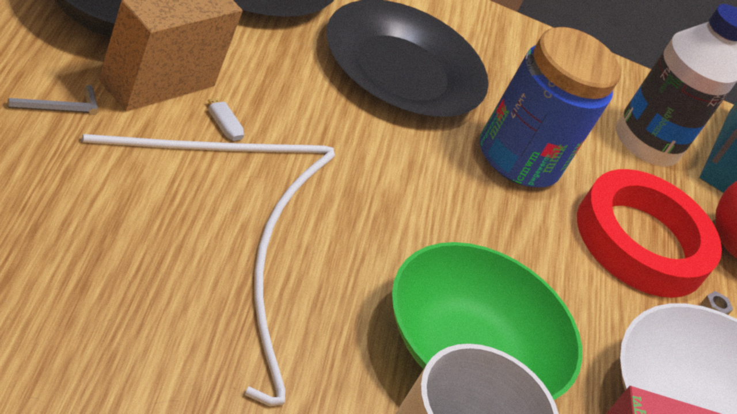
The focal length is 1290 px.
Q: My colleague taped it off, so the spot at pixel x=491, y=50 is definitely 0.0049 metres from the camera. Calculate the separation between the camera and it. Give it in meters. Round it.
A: That 0.0049 metres doesn't fit this picture. I'd estimate 1.11 metres.
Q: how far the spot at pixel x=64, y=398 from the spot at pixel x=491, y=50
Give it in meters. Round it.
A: roughly 0.54 metres
